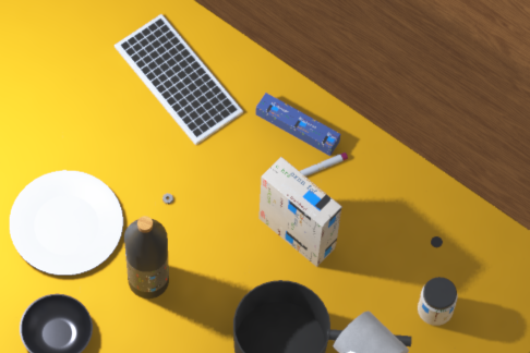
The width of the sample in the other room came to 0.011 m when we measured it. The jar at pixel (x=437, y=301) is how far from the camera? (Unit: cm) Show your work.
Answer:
Actual size ≈ 7.2 cm
Edges: (421, 296), (455, 306)
Apparent size = sqrt((455 - 421)^2 + (306 - 296)^2) = 35 px
Focal length ≈ 2160 px
Depth = focal length * actual size / apparent size = 2160 * 7.2 / 35 = 444.3 cm
